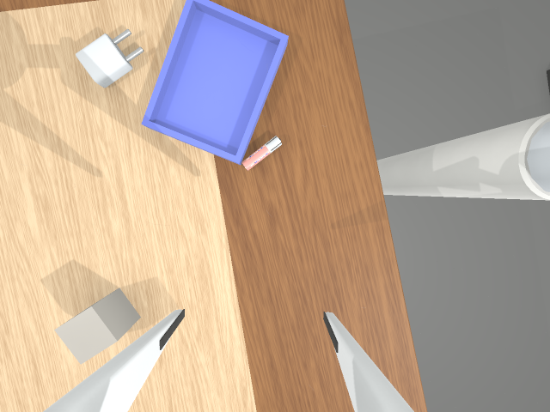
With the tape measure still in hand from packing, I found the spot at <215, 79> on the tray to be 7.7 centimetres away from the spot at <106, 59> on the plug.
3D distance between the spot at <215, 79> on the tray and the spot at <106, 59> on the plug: 7.7 centimetres
